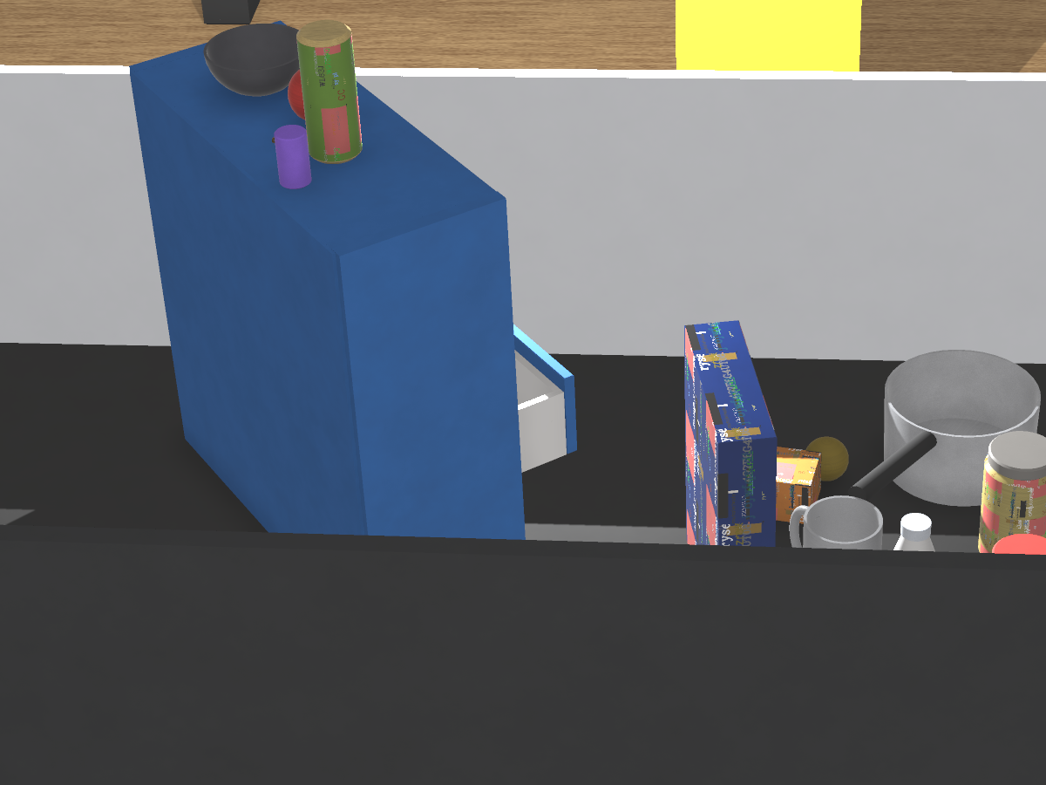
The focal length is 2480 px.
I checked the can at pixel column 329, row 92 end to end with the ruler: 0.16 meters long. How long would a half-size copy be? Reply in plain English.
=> That would be 0.08 meters.
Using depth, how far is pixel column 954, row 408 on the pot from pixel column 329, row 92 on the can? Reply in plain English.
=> Going straight from pixel column 954, row 408 on the pot to pixel column 329, row 92 on the can covers 1 meter.
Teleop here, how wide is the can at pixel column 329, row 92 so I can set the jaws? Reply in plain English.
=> Measured across, the can at pixel column 329, row 92 comes to 0.06 meters.
